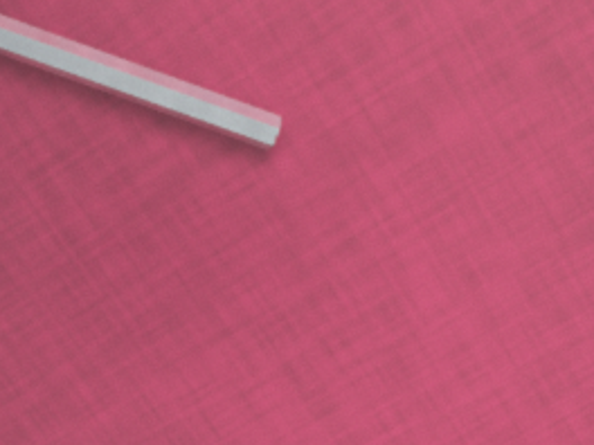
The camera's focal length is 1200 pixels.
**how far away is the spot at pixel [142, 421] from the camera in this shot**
~22 cm.

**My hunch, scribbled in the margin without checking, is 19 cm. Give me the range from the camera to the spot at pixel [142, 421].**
~22 cm.

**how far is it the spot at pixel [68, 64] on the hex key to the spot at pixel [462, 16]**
~6.6 cm.

